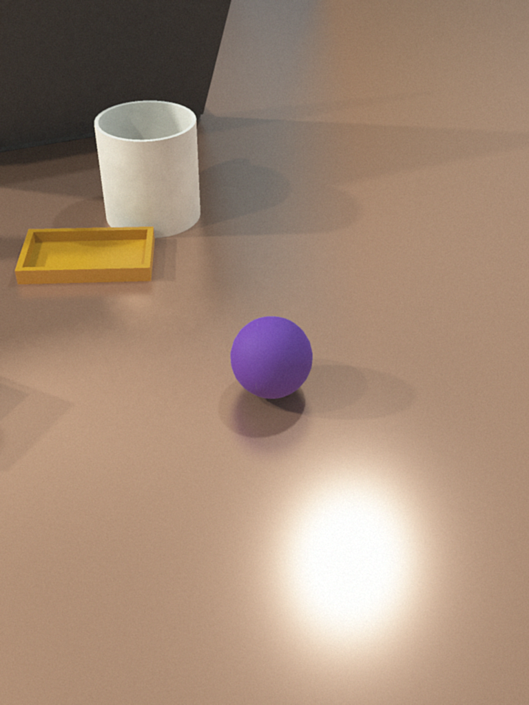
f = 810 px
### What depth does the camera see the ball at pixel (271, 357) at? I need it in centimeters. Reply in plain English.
The camera is 52.7 centimetres from the ball at pixel (271, 357).

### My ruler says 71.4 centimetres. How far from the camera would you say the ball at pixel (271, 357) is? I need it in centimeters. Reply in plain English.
From what you told me, 71.4 centimetres.

